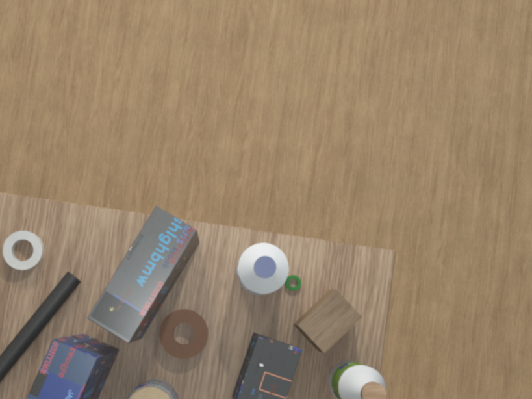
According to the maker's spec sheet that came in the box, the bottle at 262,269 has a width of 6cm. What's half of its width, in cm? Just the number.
3
